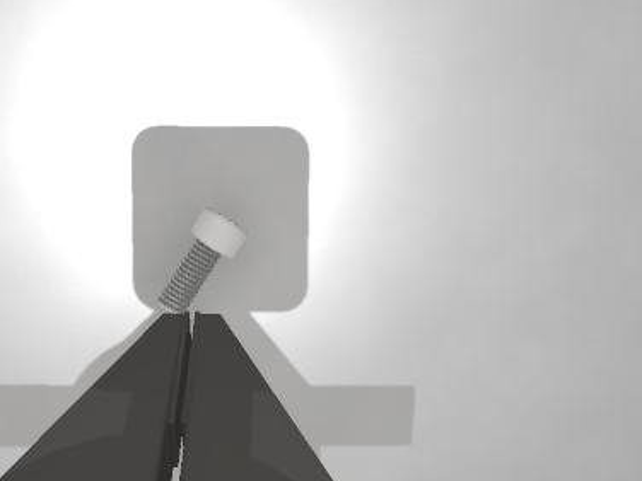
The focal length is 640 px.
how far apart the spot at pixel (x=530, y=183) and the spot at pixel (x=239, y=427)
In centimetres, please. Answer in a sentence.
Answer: It's about 16.2 cm.
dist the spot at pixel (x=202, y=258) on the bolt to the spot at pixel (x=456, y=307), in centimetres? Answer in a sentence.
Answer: They're about 8.7 cm apart.
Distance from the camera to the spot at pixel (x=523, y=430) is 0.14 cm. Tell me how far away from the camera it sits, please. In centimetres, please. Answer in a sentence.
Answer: I think there's been a mix-up: it looks like 22.7 cm, not 0.14 cm.
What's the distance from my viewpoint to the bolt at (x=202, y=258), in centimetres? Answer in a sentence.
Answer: The bolt at (x=202, y=258) sits about 19 cm away.
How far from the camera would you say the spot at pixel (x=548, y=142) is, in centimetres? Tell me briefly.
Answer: Roughly 21.9 cm from the viewpoint.
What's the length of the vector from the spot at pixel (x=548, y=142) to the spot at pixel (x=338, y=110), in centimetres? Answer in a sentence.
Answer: The distance is about 7 cm.
